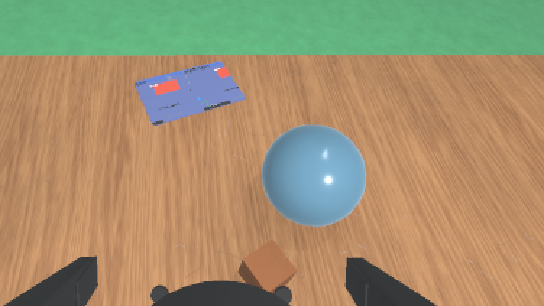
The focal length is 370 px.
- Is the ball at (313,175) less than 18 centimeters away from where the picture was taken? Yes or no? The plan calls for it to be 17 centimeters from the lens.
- no
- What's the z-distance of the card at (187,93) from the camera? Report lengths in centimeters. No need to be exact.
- about 32 centimeters
